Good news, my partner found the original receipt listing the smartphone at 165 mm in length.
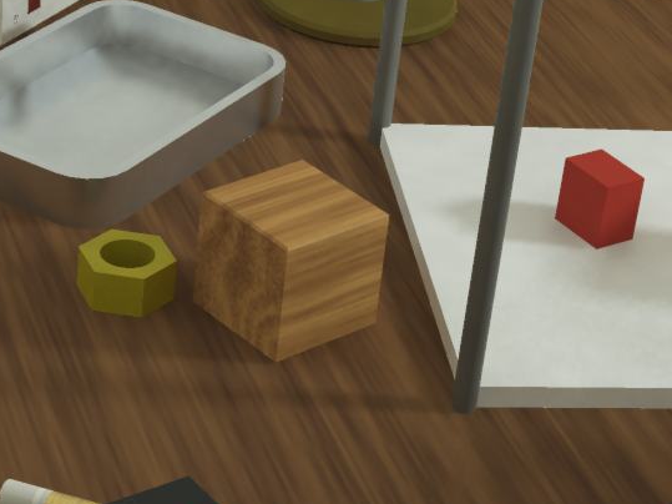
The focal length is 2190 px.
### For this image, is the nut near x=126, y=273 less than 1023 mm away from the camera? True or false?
True.

